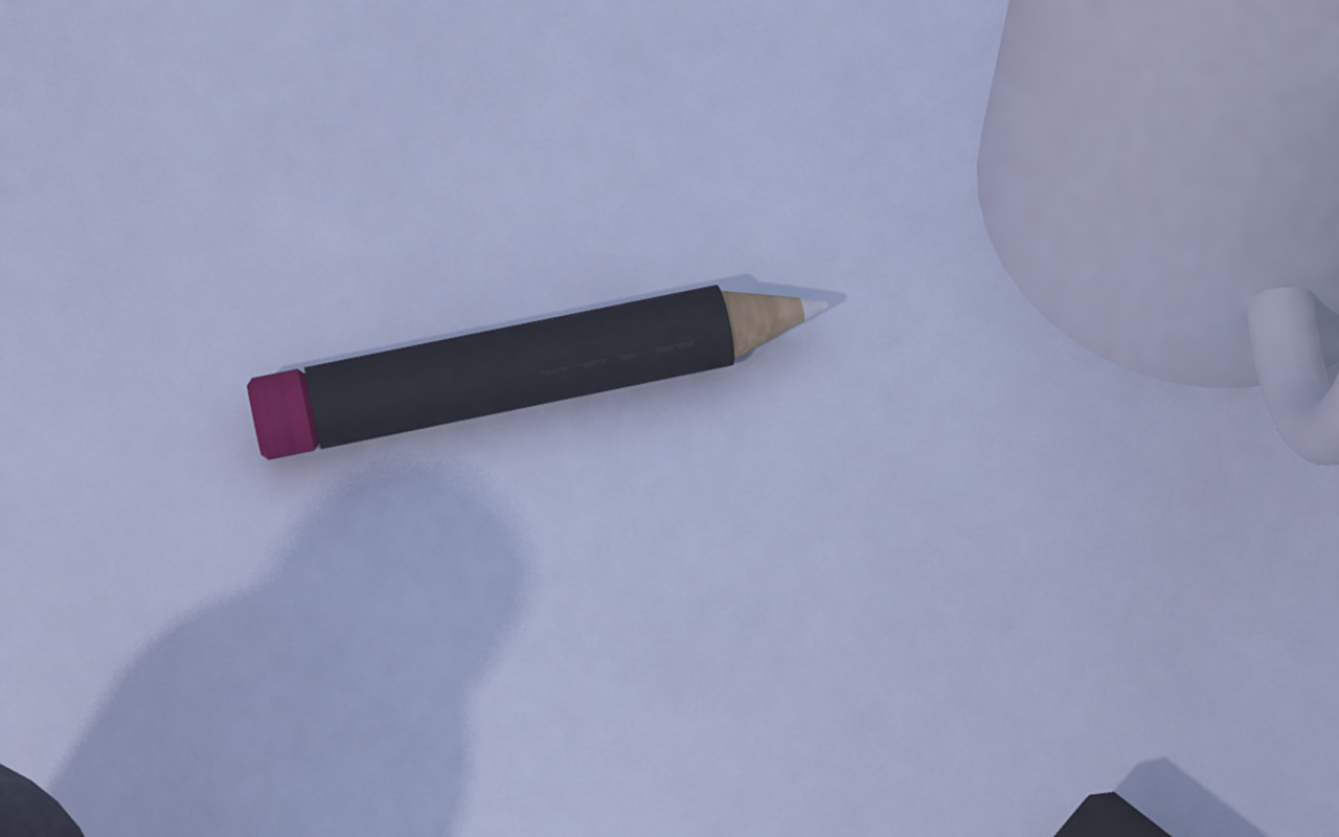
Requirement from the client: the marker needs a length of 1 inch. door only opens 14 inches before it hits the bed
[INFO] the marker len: 4 inches.
